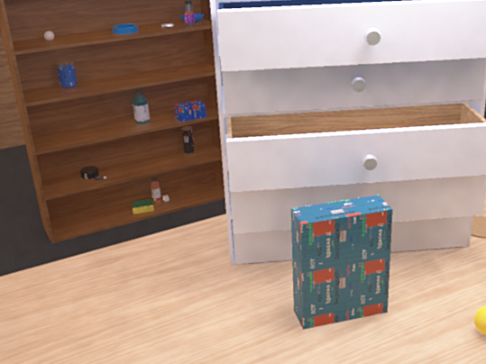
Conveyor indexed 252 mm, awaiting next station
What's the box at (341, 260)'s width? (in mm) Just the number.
175

